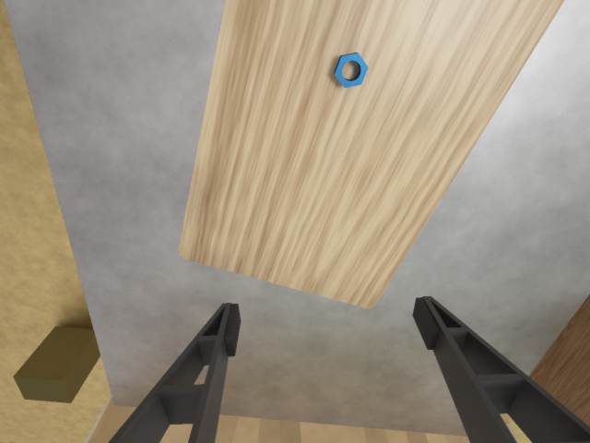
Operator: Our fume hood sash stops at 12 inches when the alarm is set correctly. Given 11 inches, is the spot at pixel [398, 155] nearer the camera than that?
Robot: no
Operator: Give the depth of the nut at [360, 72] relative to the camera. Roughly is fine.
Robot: 11 inches
